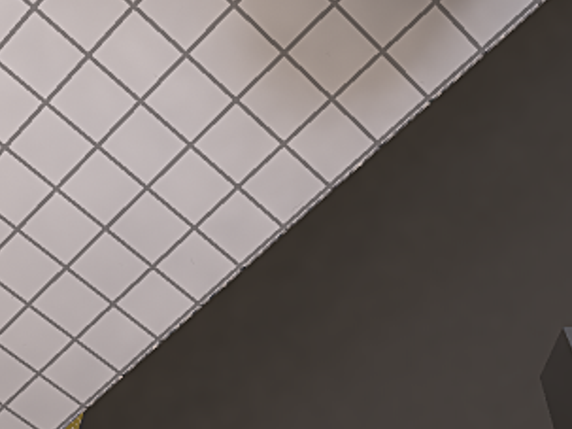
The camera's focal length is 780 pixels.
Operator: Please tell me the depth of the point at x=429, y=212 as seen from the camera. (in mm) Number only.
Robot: 471
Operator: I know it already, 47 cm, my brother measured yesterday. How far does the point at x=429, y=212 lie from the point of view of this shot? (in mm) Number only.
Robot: 470
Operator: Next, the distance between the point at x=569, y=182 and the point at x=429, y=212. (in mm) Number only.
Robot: 98
